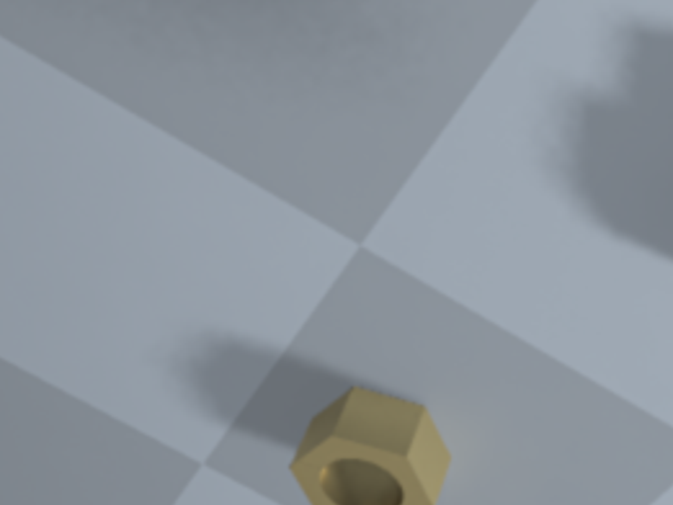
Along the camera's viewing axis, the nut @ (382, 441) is 19 cm out.
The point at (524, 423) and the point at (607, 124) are 6 cm apart.
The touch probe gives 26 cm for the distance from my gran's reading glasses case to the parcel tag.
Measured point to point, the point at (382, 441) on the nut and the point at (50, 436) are 6 cm apart.
